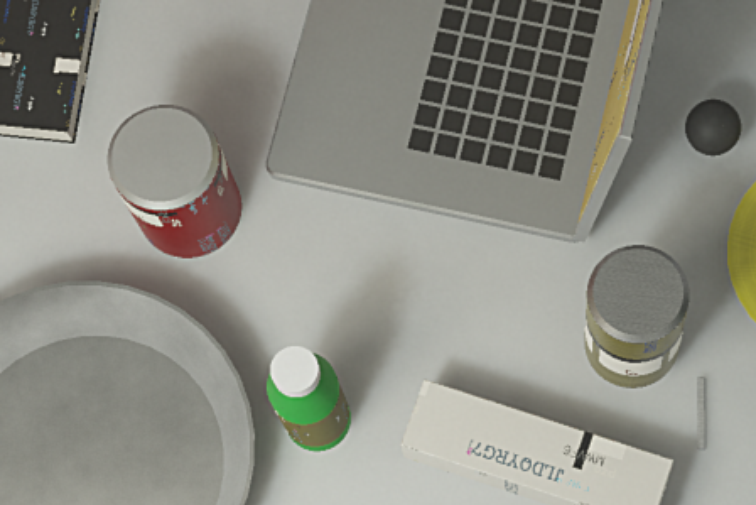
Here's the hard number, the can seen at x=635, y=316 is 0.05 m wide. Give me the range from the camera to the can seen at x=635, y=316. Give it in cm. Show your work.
True span = 5.0 cm, as given
Endpoints: (586, 311), (684, 321)
Span in the image = sqrt((684 - 586)**2 + (321 - 311)**2) = 99 px
Focal length ~ 2050 px
Distance = focal length * true span / span in the image = 2050 * 5.0 / 99 = 103.5 cm
